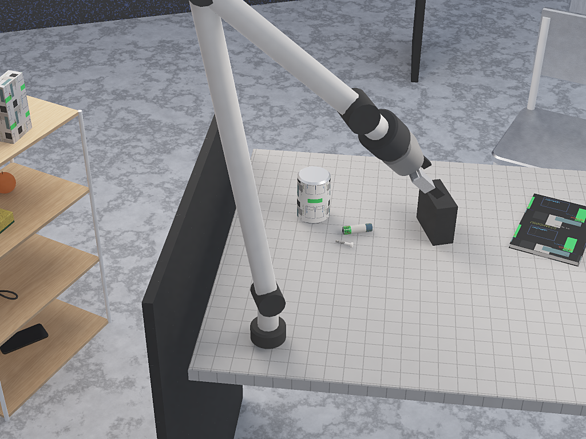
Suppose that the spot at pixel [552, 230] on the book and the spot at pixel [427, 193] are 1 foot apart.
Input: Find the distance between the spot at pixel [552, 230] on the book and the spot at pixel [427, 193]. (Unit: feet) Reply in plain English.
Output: You said it's 1 foot.
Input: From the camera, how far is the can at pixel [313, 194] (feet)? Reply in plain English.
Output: Depth: 6.9 feet.
